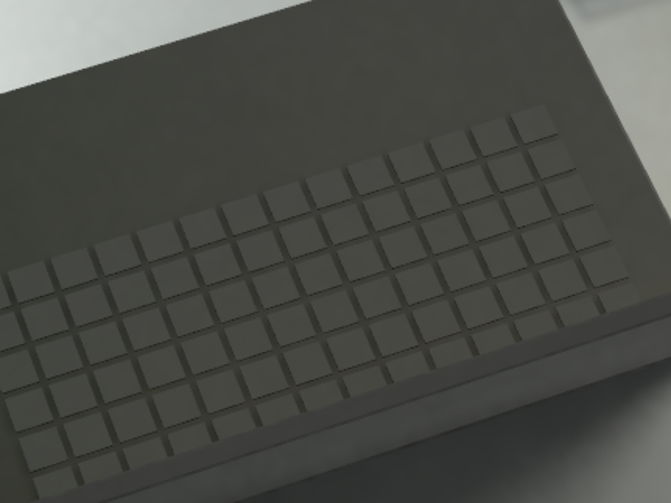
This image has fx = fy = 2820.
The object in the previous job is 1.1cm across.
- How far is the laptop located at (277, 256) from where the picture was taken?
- roughly 118.6cm
